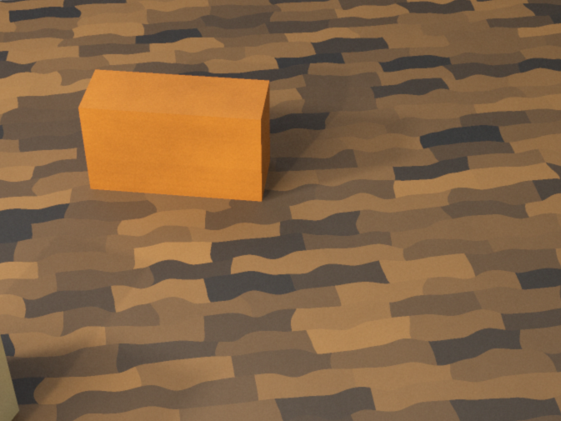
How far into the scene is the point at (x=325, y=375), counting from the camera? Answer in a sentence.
The point at (x=325, y=375) sits 41.8cm from the camera.

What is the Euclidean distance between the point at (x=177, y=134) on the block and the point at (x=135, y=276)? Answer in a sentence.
Taking depth into account, the point at (x=177, y=134) on the block and the point at (x=135, y=276) are 6.7cm apart.

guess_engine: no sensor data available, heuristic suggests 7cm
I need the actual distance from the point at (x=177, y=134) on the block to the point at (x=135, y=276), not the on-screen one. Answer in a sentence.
The vector from the point at (x=177, y=134) on the block to the point at (x=135, y=276) has a length of 6.7cm.

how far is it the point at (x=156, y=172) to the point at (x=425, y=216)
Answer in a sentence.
Measured in 3D, the distance from the point at (x=156, y=172) to the point at (x=425, y=216) is 12.4cm.

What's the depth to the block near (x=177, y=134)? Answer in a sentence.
The depth of the block near (x=177, y=134) is 47.9cm.

